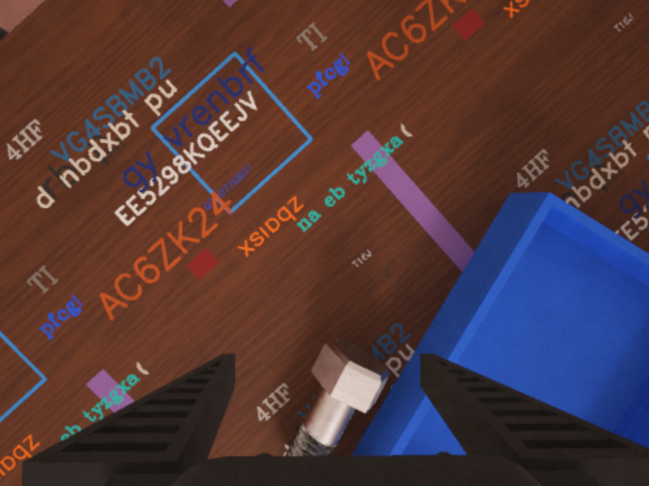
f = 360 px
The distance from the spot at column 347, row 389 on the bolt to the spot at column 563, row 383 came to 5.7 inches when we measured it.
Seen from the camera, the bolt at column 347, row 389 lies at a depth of 7.6 inches.
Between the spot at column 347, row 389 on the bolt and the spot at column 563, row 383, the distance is 5.7 inches.
